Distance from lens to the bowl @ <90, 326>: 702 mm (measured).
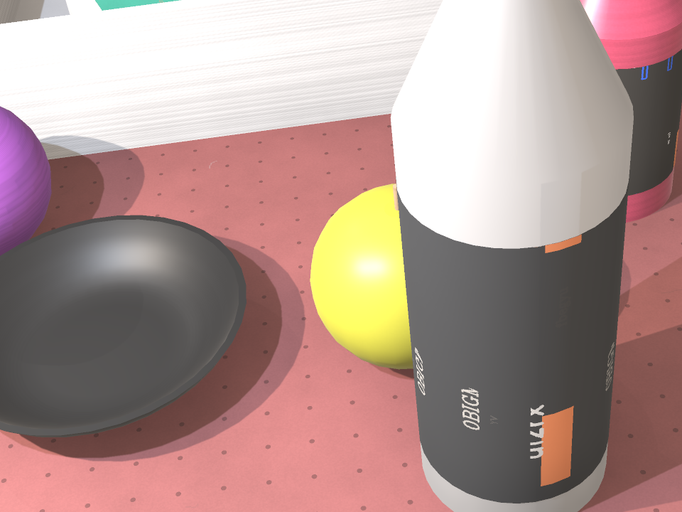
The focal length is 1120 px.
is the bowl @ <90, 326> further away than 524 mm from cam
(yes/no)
yes
